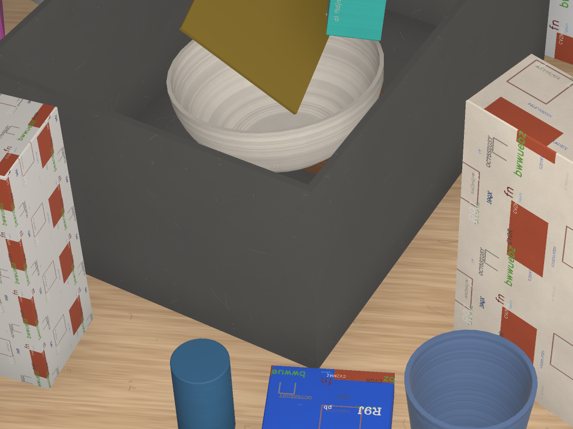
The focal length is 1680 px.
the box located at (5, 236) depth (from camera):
104.5 centimetres
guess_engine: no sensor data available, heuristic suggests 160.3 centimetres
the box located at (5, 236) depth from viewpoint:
104.5 centimetres
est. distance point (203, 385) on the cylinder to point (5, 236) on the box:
15.5 centimetres
